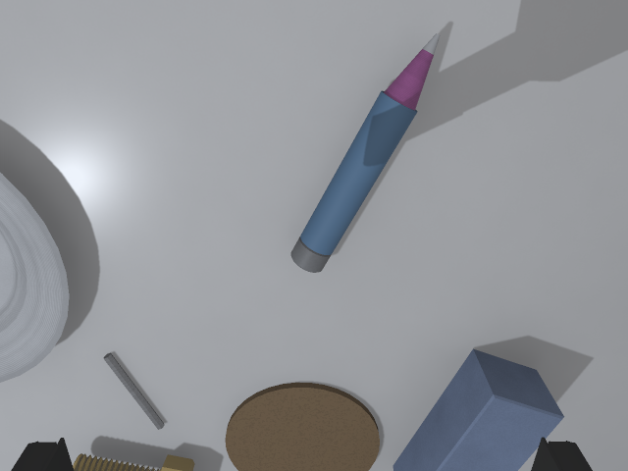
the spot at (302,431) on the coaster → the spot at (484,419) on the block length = 10.7cm
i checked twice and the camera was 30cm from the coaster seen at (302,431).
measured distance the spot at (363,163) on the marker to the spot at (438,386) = 15.7cm
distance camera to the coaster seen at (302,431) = 30cm
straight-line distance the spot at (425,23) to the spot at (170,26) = 10.8cm
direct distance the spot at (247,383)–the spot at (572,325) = 19.2cm
